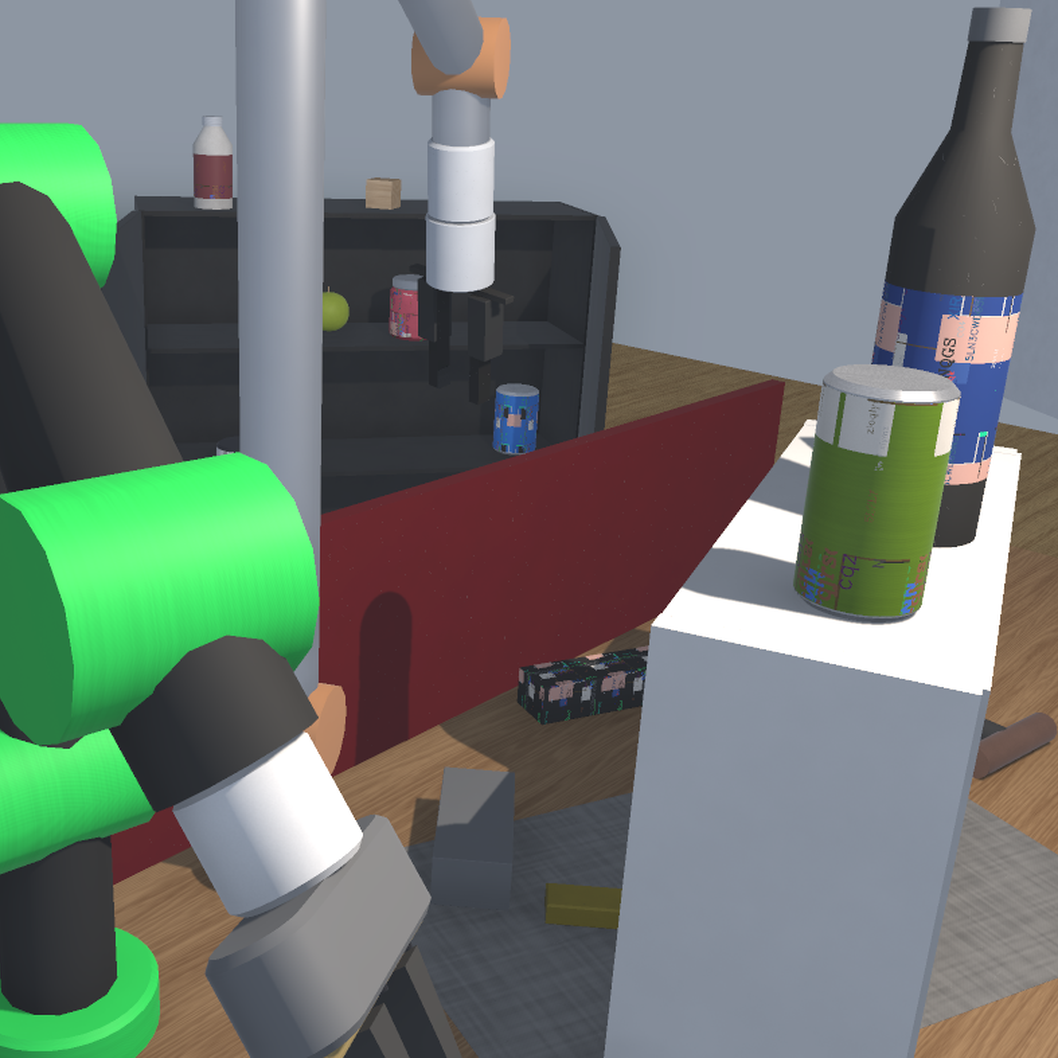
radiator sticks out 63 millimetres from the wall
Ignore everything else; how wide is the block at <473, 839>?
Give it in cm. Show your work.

Distance ~ 92.3 cm
Edges: (435, 835), (513, 841)
Size in the image = sqrt((513 - 435)**2 + (841 - 835)**2) = 78 px
Focal length ~ 1330 px
Real size = distance * size in the image / focal length = 92.3 * 78 / 1330 = 5.4 cm
